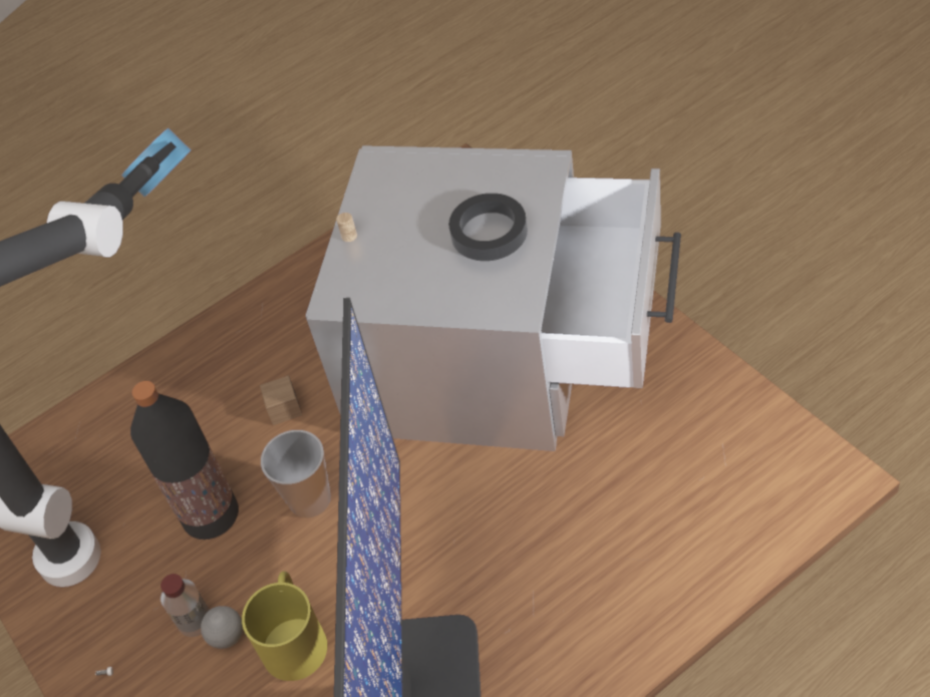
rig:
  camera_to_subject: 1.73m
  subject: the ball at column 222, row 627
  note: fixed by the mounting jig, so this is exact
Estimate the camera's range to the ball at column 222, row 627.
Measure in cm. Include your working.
Distance from the camera = 173.0 cm (as stated)
No estimate is needed, so the answer is 173.0 cm.
